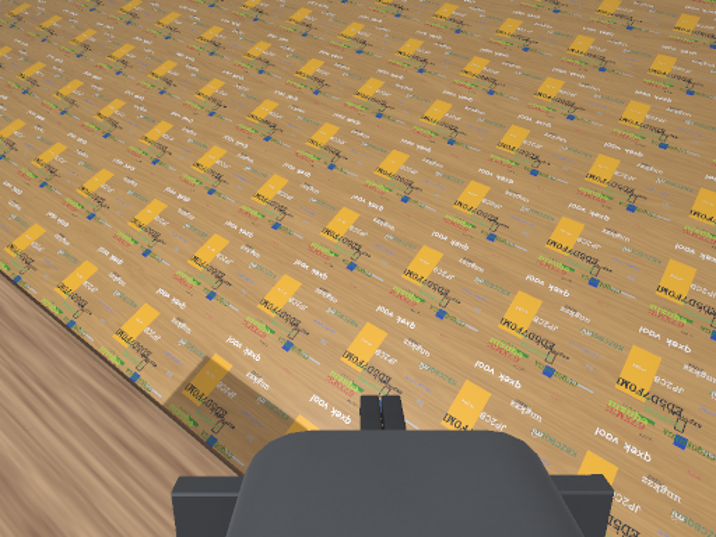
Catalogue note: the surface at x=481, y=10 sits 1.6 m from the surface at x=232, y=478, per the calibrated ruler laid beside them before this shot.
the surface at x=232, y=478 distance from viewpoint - 0.089 m
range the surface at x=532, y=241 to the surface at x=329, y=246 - 0.415 m
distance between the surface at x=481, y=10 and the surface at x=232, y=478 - 1.6 m
